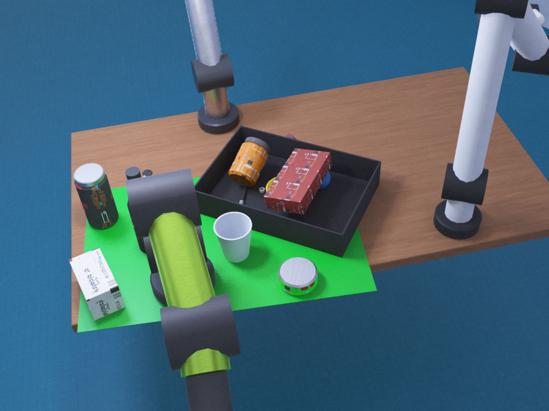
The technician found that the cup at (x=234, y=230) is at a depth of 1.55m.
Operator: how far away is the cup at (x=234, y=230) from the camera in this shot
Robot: 1.55m
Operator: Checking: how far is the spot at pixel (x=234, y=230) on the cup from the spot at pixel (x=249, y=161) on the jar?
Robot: 0.19m
